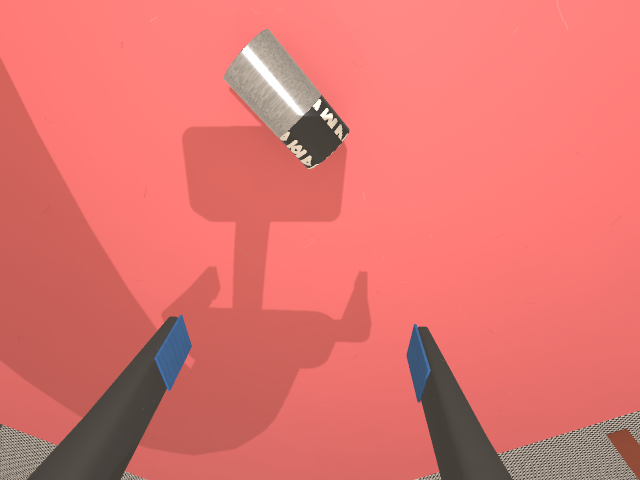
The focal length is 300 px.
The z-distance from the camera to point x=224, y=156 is 15.4 centimeters.
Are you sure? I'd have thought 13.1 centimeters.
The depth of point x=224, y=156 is 15.4 centimeters.
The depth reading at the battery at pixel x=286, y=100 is 11.6 centimeters.
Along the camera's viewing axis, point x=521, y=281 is 19.3 centimeters out.
